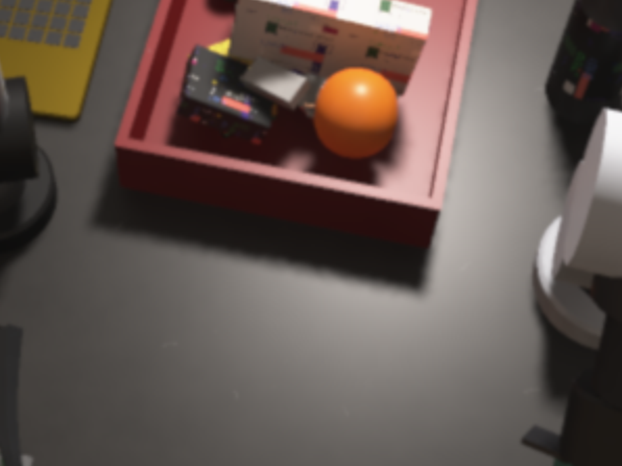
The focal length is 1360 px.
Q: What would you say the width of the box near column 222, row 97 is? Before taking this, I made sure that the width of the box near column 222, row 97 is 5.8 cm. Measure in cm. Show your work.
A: Actual size ≈ 5.8 cm (your figure)
There's nothing to calculate: the width is 5.8 cm.
